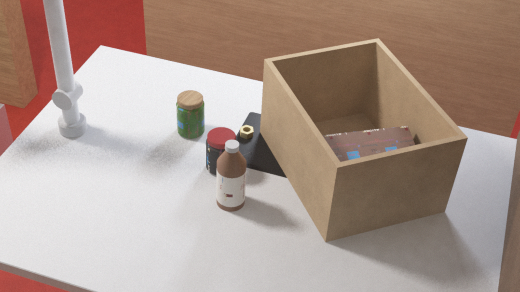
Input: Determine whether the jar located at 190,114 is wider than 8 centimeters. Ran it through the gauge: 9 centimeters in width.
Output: Yep
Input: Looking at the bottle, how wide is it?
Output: 8 centimeters
